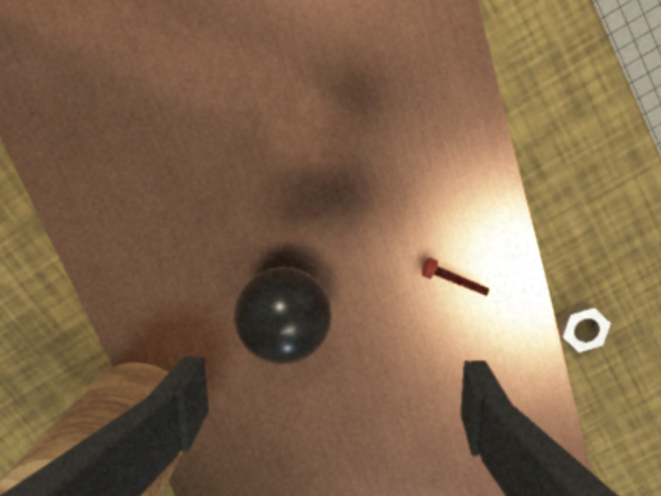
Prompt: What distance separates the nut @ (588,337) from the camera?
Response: 28.1 cm

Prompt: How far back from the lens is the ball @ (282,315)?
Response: 24.6 cm

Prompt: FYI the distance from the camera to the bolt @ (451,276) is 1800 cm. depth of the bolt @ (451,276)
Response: That 1800 cm doesn't fit this picture. I'd estimate 27.5 cm.

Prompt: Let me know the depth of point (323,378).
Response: 29.7 cm

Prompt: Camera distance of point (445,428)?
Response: 30 cm

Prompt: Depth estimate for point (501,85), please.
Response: 26.2 cm

